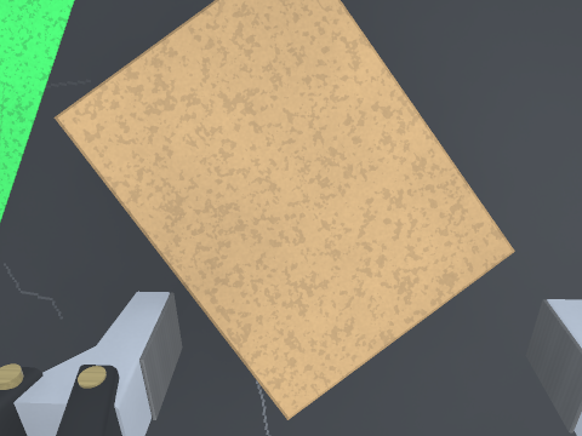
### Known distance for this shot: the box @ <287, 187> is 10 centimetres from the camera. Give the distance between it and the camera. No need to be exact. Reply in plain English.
It's 10 centimetres.

